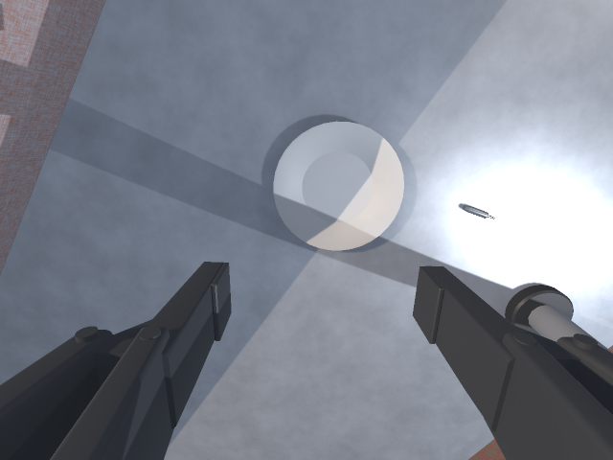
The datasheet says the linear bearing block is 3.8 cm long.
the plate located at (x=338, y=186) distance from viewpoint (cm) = 42.9
